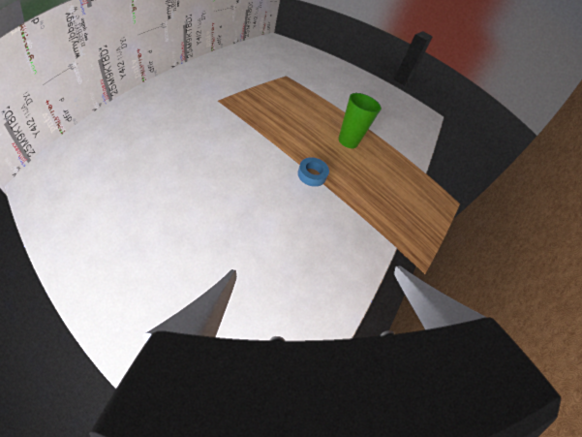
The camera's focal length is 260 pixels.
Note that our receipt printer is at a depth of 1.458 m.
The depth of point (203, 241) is 0.369 m.
